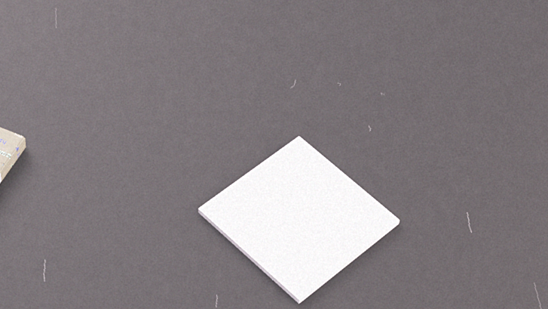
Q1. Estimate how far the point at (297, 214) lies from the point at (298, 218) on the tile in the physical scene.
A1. That's roughly 3 mm.

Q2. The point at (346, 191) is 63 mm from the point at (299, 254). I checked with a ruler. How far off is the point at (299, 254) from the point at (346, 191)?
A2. 63 mm, going by the figure you gave.

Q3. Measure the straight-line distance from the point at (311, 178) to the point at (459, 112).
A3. Straight line: 131 mm.

